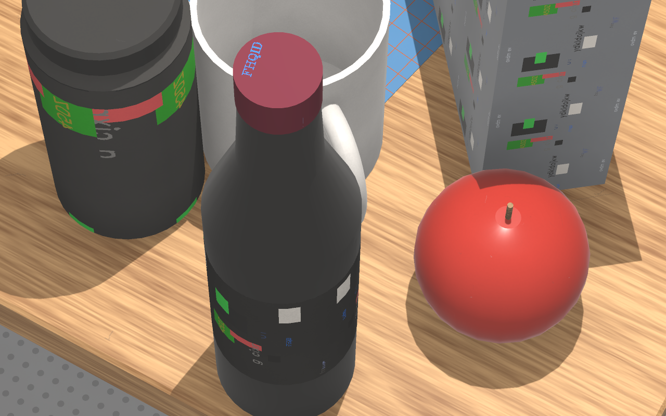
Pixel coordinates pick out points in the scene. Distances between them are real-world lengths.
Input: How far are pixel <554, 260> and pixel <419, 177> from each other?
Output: 4 inches.
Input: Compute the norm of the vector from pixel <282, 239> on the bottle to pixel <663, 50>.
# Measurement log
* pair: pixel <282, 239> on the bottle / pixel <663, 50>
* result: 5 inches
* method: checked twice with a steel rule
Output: 5 inches.
